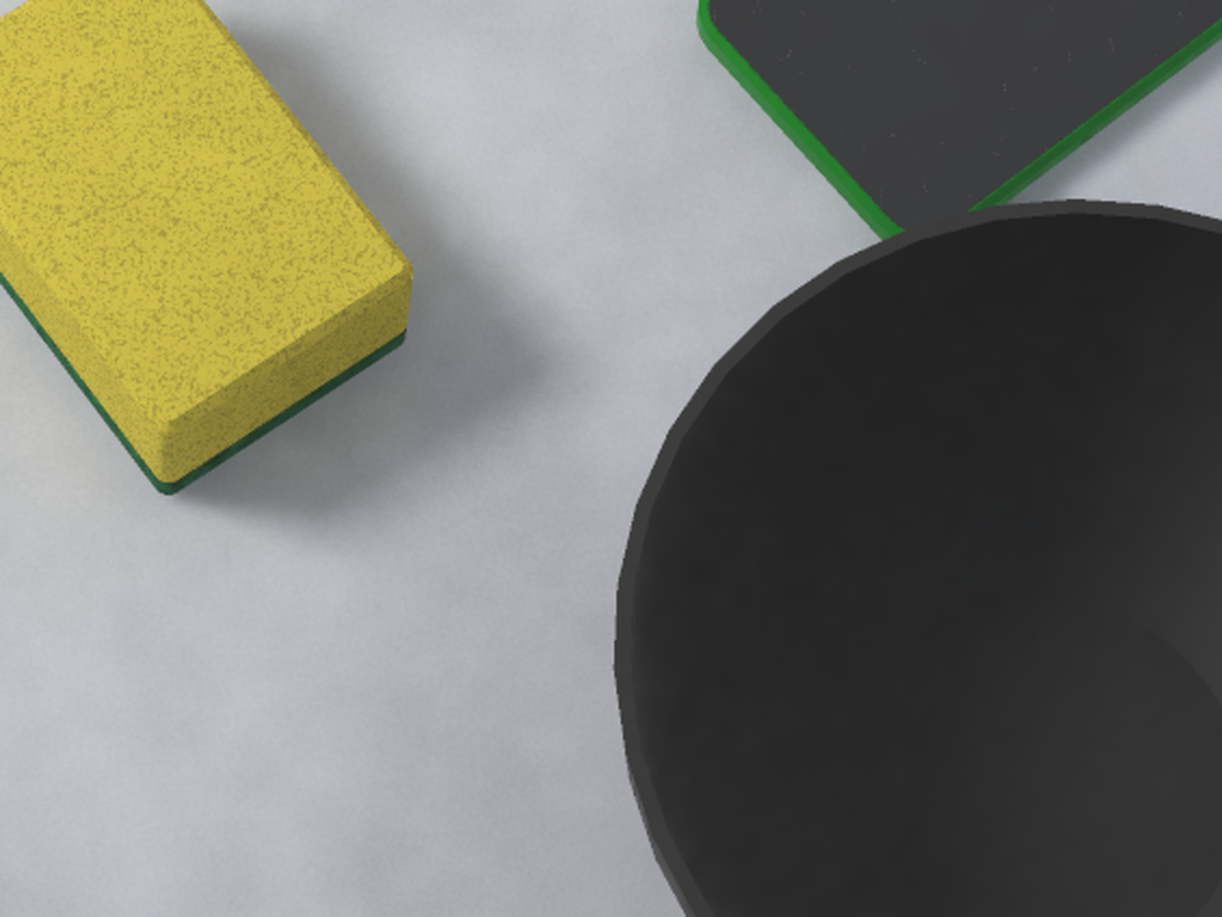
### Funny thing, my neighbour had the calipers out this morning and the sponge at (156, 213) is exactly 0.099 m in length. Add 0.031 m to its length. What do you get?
0.13 m

